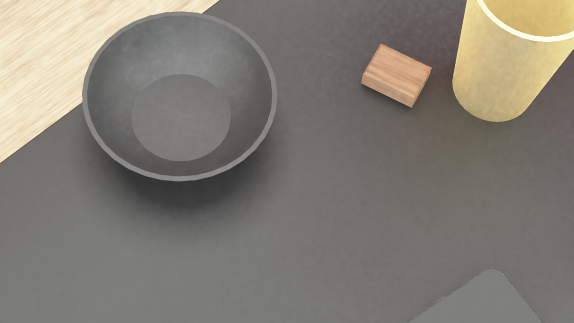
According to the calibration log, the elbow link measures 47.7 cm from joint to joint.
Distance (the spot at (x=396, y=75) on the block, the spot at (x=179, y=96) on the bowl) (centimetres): 13.8
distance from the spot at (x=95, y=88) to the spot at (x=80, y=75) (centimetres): 45.3
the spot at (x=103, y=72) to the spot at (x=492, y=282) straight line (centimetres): 26.7
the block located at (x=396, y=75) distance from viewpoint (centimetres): 72.7
